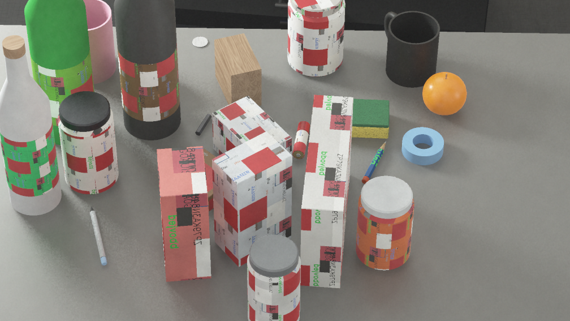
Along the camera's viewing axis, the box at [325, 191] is 2.21 metres out.
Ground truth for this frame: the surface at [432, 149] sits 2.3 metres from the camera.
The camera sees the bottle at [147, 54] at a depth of 2.22 metres.
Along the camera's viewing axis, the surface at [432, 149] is 2.3 metres out.
